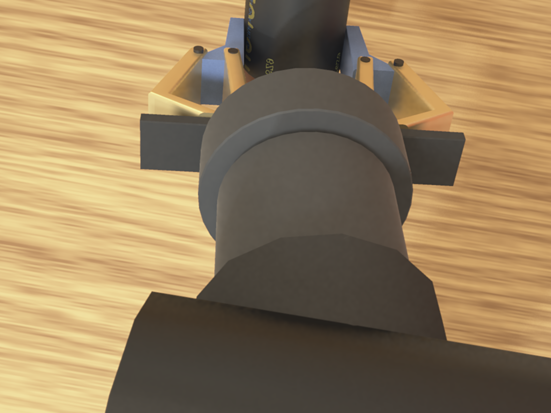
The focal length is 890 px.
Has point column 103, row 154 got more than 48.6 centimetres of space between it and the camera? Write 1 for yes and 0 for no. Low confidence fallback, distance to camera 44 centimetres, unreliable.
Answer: 1.
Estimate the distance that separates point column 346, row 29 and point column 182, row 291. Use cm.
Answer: Roughly 24.4 centimetres.
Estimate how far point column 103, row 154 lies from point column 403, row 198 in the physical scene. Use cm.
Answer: Roughly 31.3 centimetres.
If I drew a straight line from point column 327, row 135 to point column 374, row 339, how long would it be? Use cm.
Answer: Roughly 10.6 centimetres.
